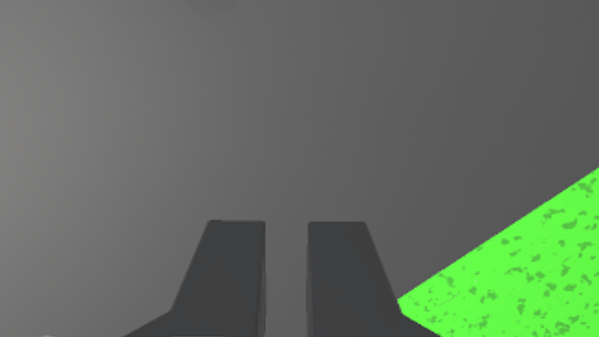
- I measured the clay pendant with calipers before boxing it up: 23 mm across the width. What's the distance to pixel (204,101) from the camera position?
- 214 mm
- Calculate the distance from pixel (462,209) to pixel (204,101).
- 96 mm
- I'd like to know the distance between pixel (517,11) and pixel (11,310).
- 229 mm
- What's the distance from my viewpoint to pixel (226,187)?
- 228 mm
